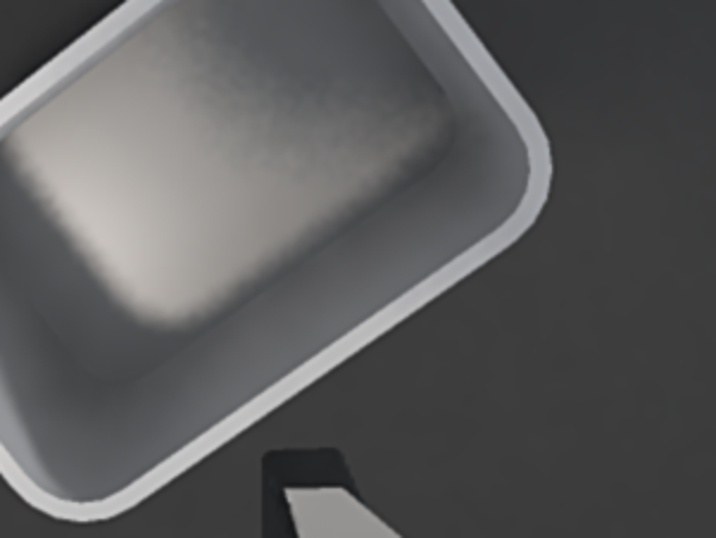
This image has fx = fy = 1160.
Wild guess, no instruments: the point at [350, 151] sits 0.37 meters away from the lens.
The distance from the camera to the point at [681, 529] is 0.34 meters.
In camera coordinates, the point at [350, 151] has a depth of 0.3 meters.
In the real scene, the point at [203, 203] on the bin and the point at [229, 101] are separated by 0.03 meters, point to point.
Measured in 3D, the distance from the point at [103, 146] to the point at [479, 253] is 0.11 meters.
